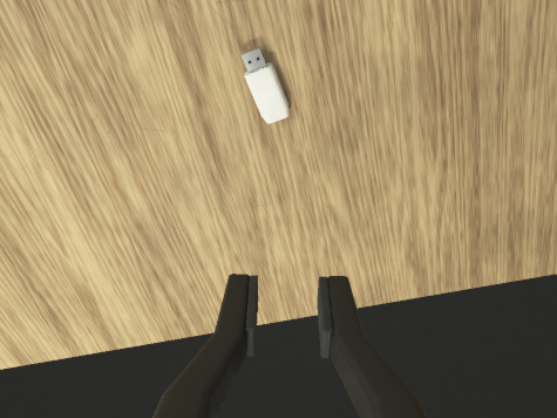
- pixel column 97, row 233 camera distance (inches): 15.3
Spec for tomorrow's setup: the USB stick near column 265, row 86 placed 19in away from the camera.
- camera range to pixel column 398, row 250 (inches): 15.9
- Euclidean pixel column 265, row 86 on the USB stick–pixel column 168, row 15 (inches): 2.7
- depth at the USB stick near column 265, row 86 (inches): 12.5
